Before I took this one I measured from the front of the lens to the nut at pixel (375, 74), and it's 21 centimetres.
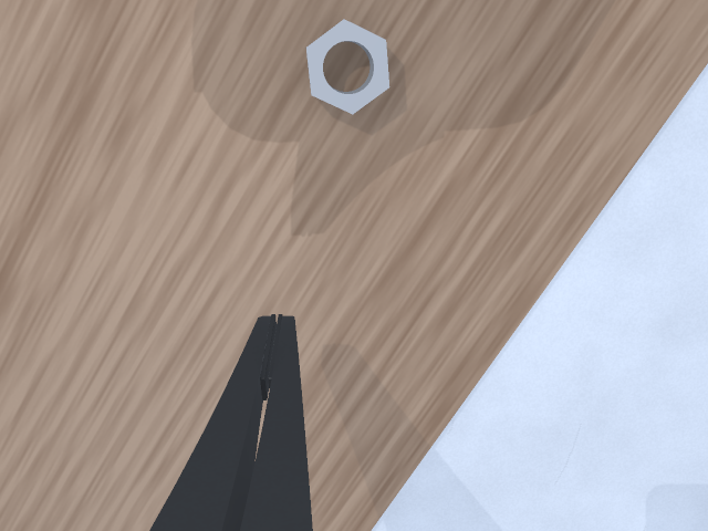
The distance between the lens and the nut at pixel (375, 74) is 21 centimetres.
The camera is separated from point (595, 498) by 28.7 centimetres.
